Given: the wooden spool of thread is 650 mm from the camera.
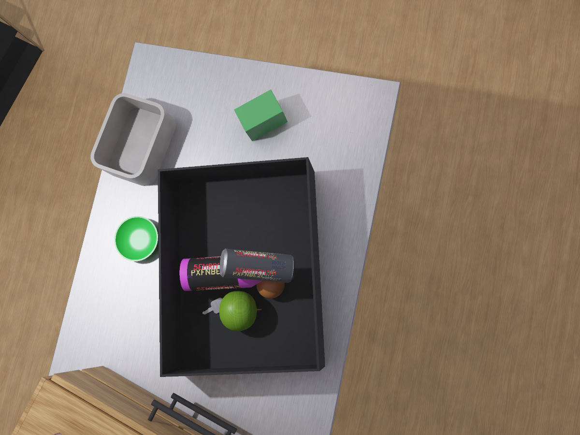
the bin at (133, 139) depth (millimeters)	1388
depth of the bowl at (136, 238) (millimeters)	1349
